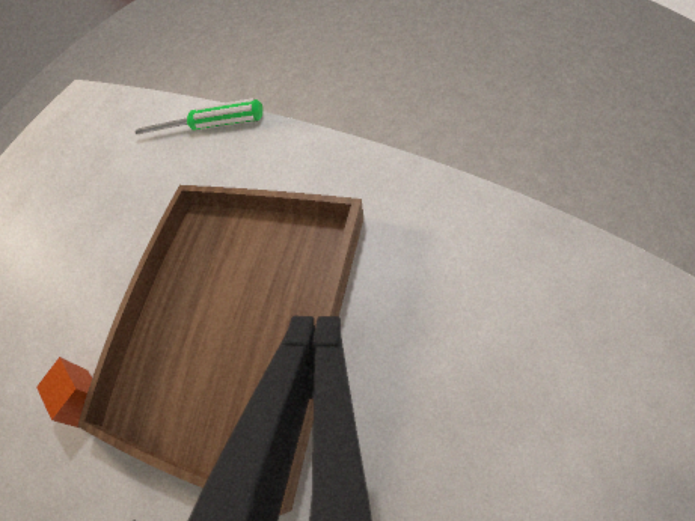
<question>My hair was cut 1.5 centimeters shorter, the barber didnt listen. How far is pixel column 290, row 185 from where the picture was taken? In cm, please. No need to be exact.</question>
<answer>28 centimeters</answer>
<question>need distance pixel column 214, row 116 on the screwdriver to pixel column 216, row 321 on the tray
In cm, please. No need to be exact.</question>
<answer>19 centimeters</answer>
